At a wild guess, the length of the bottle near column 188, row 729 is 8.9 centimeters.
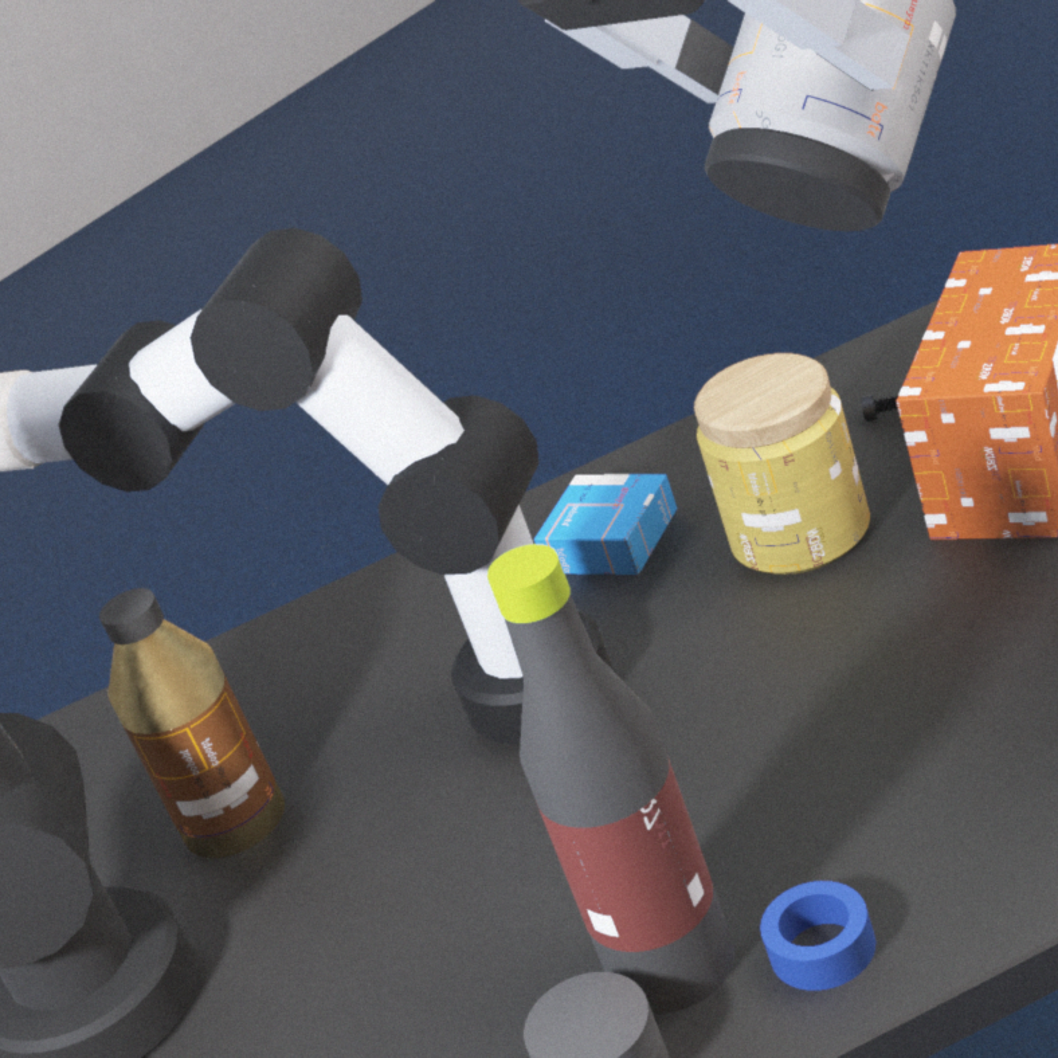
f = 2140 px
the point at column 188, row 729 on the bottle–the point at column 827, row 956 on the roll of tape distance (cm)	35.9
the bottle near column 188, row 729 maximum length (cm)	15.6
